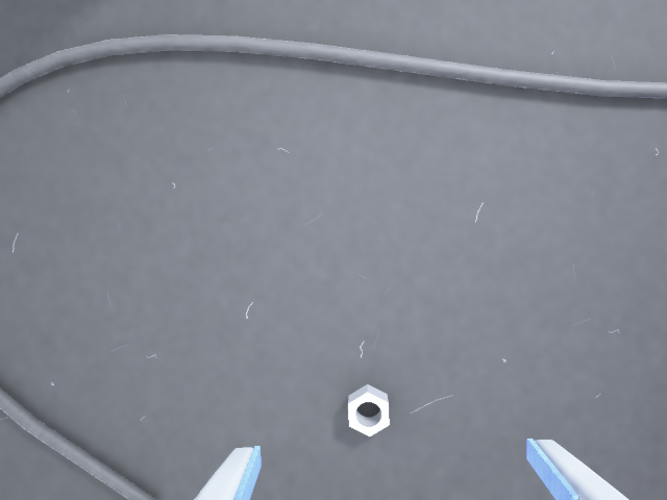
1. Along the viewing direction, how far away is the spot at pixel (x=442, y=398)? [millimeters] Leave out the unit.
145
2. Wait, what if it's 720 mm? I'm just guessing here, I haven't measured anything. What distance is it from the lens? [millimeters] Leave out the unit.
145
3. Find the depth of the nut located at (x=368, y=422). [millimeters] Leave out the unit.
144
